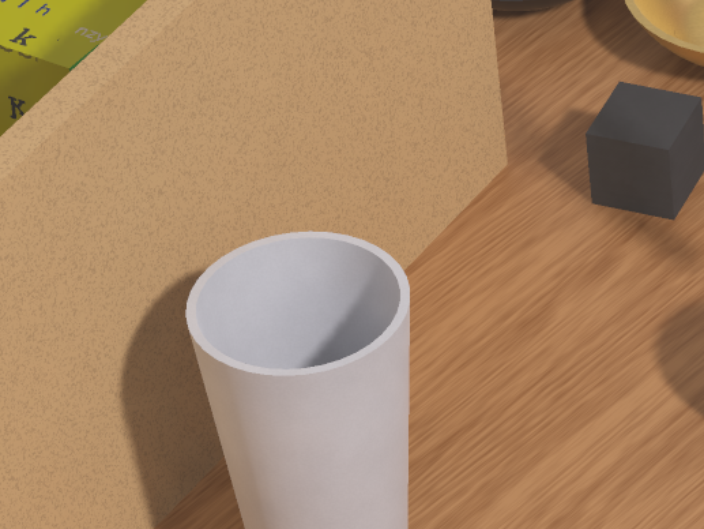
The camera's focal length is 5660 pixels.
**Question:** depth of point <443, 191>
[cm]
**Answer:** Its depth is about 188 centimeters.

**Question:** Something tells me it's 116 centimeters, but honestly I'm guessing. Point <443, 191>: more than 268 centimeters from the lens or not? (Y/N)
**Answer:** N.

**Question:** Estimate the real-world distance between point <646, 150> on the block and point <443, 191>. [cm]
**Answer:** approx 7 centimeters

